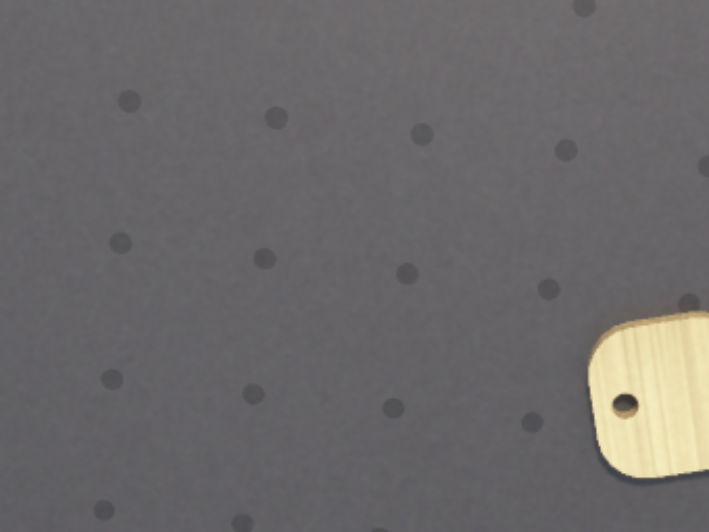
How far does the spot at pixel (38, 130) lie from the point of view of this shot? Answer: 203 mm
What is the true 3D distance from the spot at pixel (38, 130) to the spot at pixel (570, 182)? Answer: 76 mm
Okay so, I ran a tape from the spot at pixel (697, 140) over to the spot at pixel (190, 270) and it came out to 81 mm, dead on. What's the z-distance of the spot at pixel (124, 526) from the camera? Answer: 233 mm
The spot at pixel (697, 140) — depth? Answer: 207 mm
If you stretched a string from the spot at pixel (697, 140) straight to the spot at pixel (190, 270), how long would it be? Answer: 81 mm
